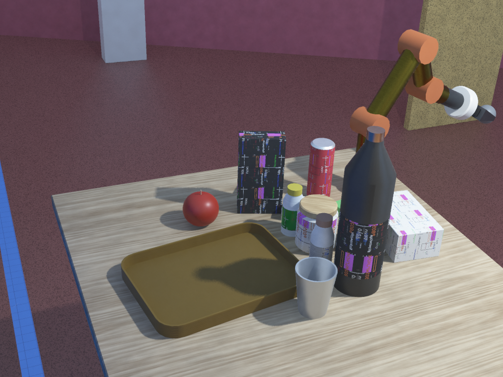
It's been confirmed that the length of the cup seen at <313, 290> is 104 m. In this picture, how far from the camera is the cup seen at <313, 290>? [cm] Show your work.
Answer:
104 m can't be right, so I'll go by the picture.
Physical span ≈ 10.4 cm
Endpoints: (316, 257), (316, 318)
Apparent span = 318 − 257 = 61 px
Focal length ≈ 690 px
Depth = focal length × physical span ÷ apparent span = 690 × 10.4 ÷ 61 = 117.6 cm
